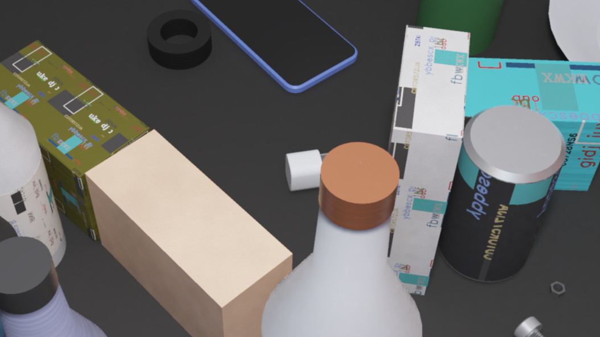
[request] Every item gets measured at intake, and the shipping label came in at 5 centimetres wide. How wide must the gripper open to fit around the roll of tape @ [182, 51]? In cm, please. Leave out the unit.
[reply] 5.3
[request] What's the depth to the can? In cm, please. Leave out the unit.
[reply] 60.6
